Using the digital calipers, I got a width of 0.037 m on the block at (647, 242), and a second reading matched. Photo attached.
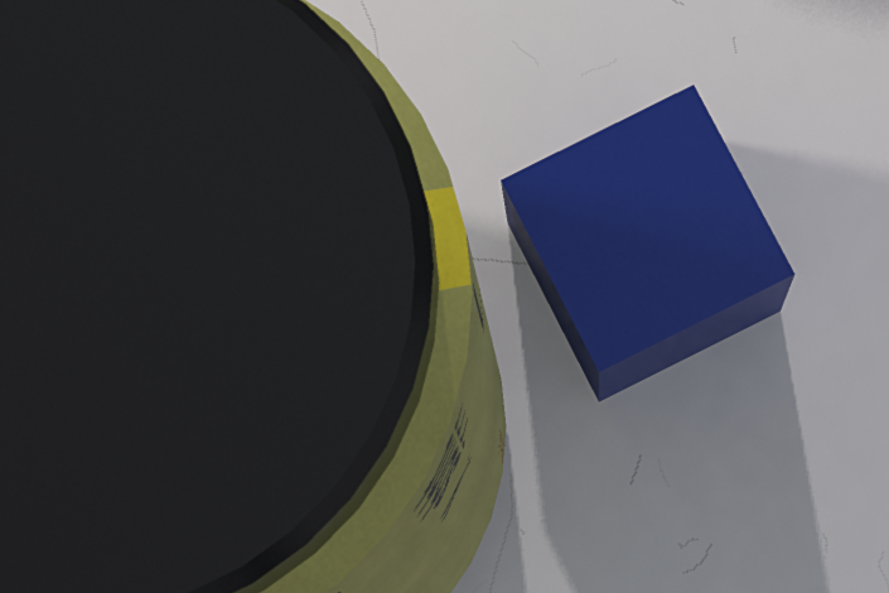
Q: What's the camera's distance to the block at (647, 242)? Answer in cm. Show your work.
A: True span: about 3.7 cm (from the question)
Endpoints: (544, 293), (749, 190)
Span in pixels = sqrt((749 - 544)^2 + (293 - 190)^2) = 229 px
Focal length: about 2710 px
Depth = focal length * true span / span in pixels = 2710 * 3.7 / 229 = 43.8 cm
